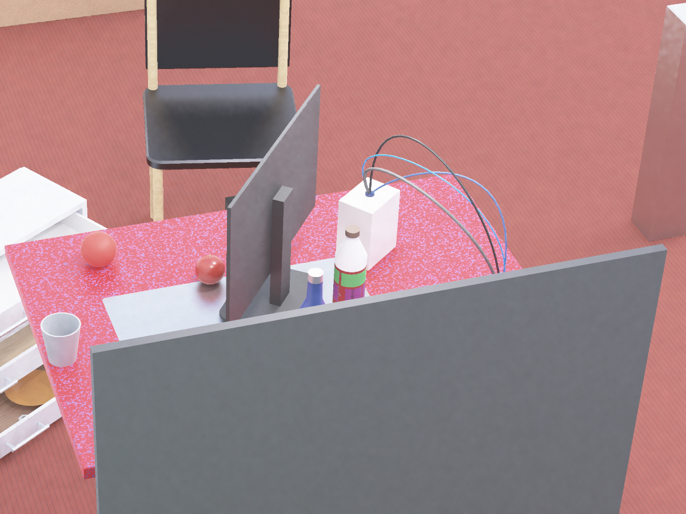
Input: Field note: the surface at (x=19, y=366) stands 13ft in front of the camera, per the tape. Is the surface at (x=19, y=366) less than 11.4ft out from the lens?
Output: No.
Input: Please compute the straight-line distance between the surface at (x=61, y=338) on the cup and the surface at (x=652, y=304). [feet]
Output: I get 3.1ft.
